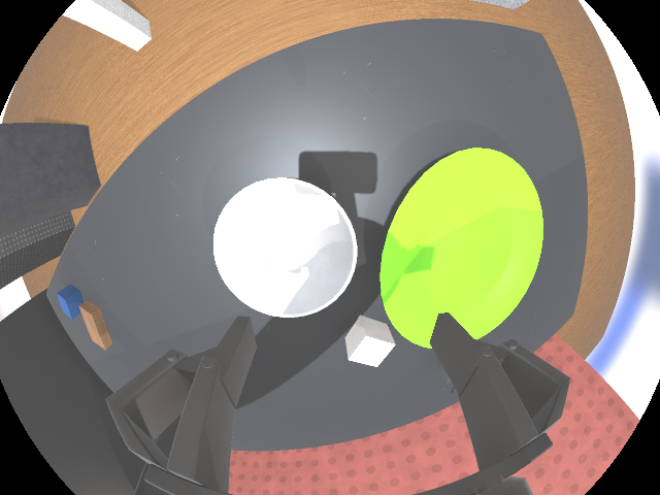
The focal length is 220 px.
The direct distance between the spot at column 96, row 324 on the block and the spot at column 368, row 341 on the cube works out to 412 mm.
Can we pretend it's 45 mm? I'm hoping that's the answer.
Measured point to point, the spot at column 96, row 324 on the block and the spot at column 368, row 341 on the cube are 412 mm apart.
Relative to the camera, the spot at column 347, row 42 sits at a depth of 136 mm.
